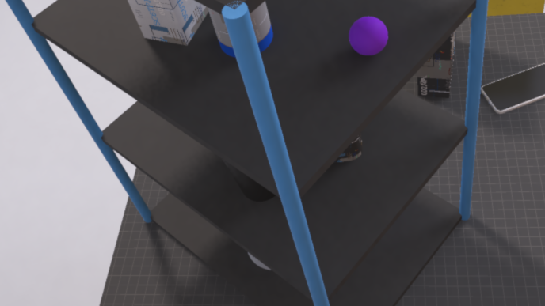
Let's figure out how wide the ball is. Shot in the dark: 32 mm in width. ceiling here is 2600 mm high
39 mm
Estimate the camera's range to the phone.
1234 mm
